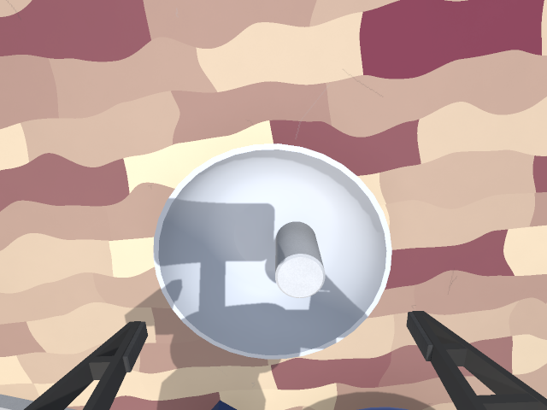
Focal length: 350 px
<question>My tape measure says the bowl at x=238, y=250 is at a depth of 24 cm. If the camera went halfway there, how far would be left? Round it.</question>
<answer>12 cm</answer>
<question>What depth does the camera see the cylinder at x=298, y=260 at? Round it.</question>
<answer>~18 cm</answer>
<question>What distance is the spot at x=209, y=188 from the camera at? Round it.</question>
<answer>~21 cm</answer>
